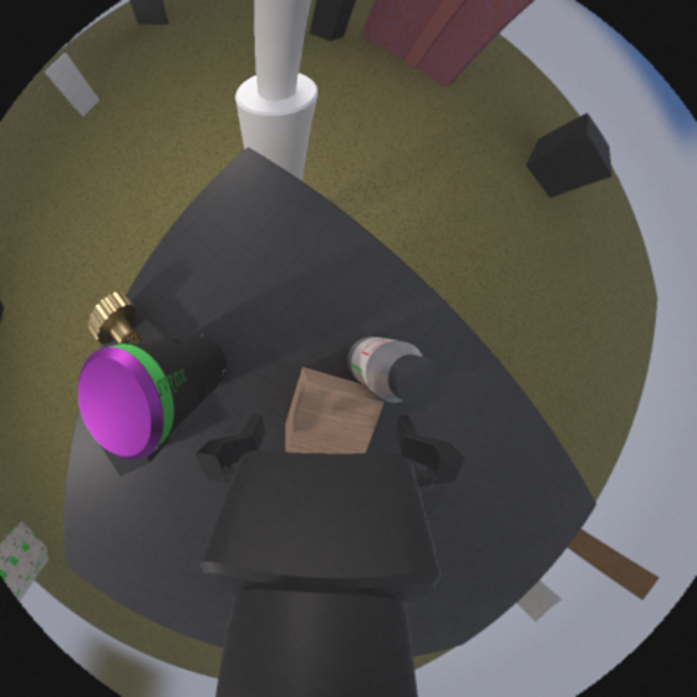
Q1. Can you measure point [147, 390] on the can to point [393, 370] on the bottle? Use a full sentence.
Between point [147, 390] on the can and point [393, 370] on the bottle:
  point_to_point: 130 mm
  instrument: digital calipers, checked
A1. A string stretched from point [147, 390] on the can to point [393, 370] on the bottle would measure 130 mm.

